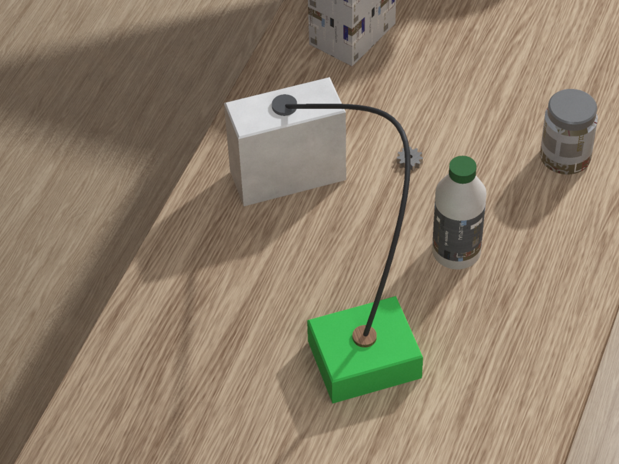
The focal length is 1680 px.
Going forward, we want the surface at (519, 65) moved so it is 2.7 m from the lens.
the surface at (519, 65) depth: 2.1 m
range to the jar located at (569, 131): 2 m
